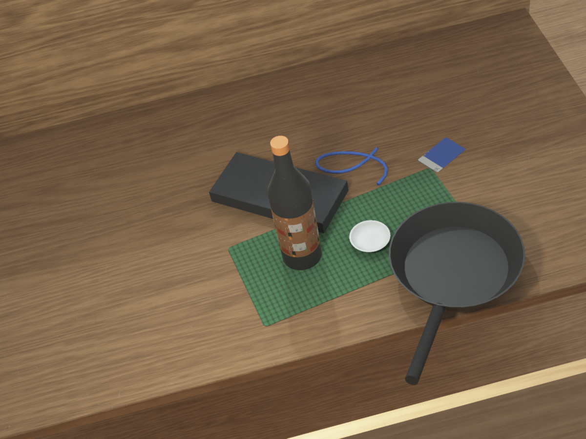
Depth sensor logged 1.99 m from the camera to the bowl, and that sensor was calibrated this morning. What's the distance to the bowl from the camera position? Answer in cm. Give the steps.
Distance ≈ 199.0 cm (your figure)
There's nothing to calculate: the depth is 199.0 cm.
